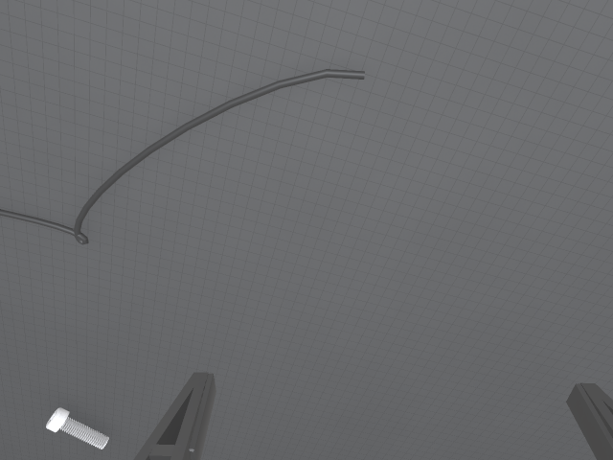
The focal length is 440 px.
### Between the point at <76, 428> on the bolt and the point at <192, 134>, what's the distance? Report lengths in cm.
30.8 centimeters

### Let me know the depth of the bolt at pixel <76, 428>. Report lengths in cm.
39.3 centimeters

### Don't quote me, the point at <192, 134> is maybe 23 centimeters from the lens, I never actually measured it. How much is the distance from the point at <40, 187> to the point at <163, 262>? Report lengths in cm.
8.7 centimeters

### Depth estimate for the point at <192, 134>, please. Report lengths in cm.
24.7 centimeters

